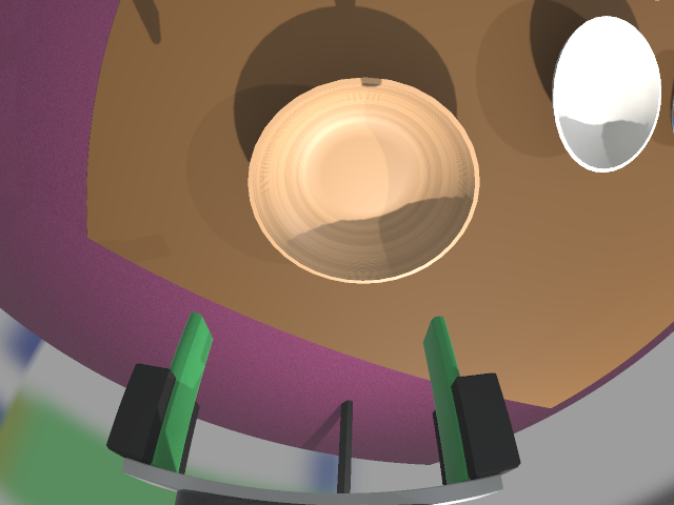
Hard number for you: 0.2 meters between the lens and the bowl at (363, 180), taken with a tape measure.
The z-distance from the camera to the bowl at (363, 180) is 0.2 meters.
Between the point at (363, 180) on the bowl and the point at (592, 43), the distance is 0.19 meters.
